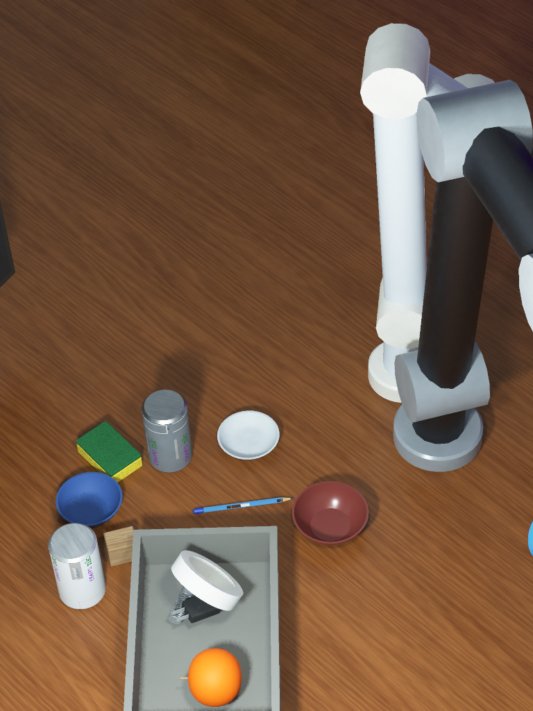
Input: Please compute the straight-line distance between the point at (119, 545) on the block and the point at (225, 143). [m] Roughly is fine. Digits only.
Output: 0.9
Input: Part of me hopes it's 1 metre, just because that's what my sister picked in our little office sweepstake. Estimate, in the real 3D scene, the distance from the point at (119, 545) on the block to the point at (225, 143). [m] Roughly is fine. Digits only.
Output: 0.9
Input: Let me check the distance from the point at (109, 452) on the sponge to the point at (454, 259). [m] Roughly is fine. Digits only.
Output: 0.6
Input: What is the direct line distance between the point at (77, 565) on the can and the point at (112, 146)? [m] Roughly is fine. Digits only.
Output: 1
